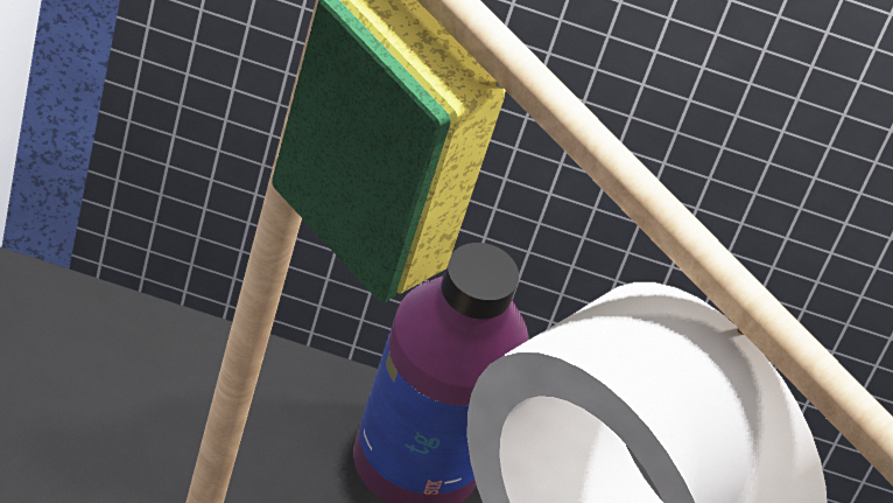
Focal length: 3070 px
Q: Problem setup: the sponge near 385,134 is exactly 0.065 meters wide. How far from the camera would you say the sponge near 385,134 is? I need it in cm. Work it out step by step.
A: Physical size: about 6.5 cm (as stated)
Endpoints: (292, 105), (479, 167)
Size in the image = sqrt((479 - 292)^2 + (167 - 105)^2) = 197 px
Distance = focal length * physical size / size in the image = 3070 * 6.5 / 197 = 101.3 cm
